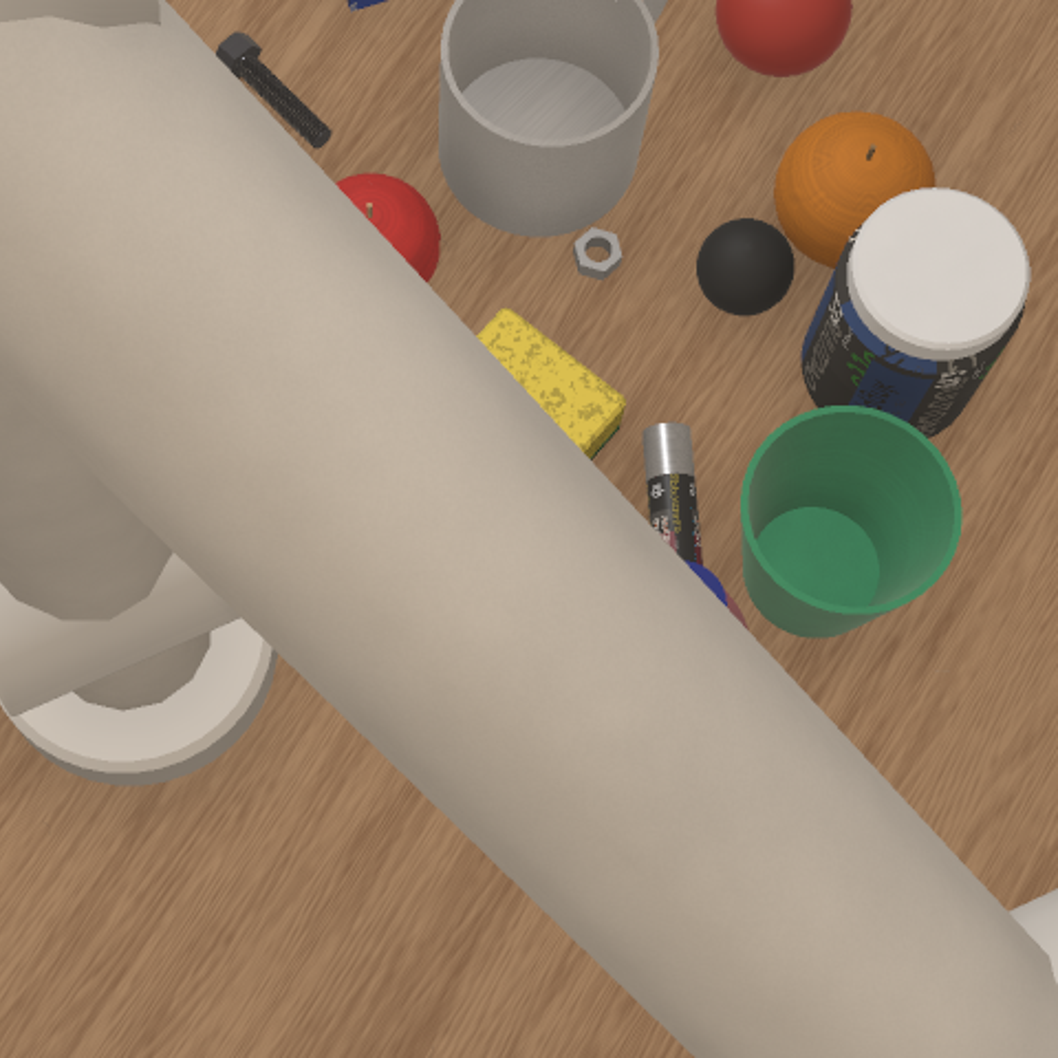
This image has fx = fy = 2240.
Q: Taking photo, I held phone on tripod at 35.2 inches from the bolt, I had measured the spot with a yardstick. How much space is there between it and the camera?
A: 35.2 inches
